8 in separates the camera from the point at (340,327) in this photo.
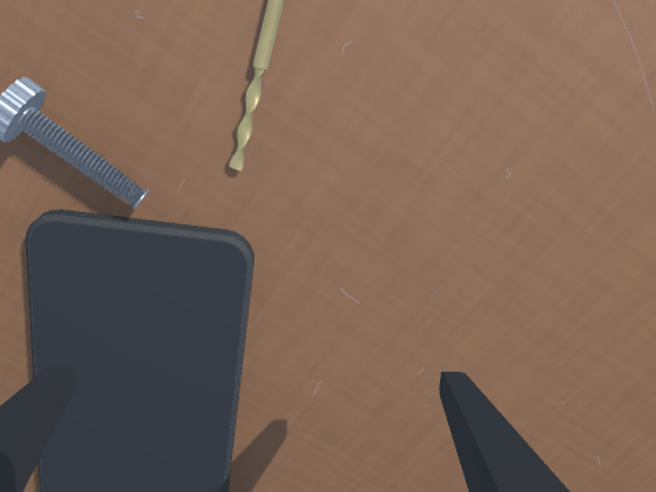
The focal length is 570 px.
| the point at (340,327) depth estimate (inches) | 8 |
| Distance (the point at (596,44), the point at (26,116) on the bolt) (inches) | 6.5 |
